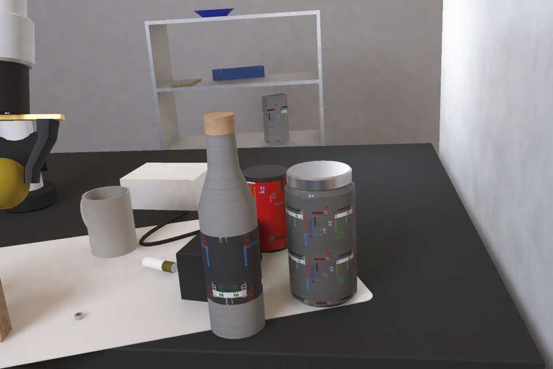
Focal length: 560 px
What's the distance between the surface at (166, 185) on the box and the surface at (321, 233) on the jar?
446 millimetres
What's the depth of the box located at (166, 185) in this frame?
969 millimetres
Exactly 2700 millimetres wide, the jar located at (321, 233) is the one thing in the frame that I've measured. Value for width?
Roughly 76 millimetres. The 2700 millimetres figure must have the wrong number or unit.
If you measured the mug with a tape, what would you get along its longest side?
109 millimetres
